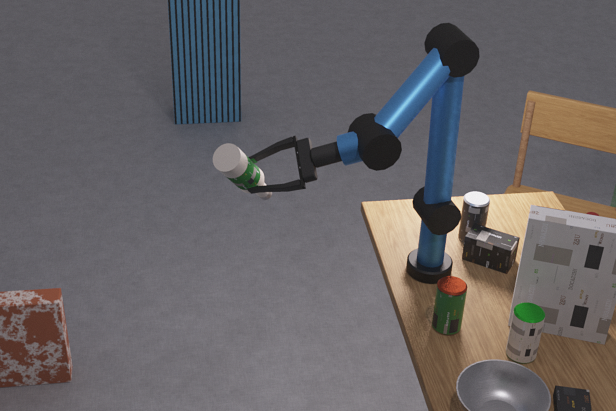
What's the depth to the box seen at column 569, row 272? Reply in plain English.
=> The distance between the lens and the box seen at column 569, row 272 is 2 m.
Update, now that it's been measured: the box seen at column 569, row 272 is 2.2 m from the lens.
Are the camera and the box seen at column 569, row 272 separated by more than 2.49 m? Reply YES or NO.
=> NO
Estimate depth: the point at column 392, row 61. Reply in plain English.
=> The distance between the lens and the point at column 392, row 61 is 6.07 m.
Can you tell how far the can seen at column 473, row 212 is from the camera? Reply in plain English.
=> The can seen at column 473, row 212 is at a depth of 2.55 m.
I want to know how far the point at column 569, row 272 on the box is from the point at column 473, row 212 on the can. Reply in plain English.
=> The point at column 569, row 272 on the box and the point at column 473, row 212 on the can are 0.41 m apart.
